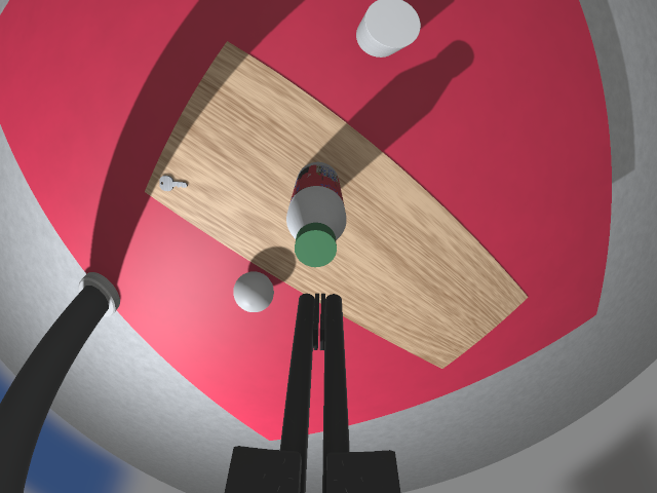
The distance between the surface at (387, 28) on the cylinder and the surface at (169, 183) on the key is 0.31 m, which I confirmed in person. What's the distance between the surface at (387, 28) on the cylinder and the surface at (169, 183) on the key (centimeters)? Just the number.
31
